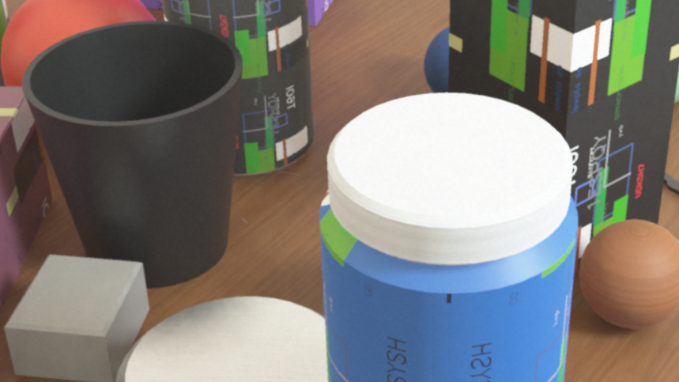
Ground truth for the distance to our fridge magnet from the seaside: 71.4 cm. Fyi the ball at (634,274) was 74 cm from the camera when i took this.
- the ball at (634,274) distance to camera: 74 cm
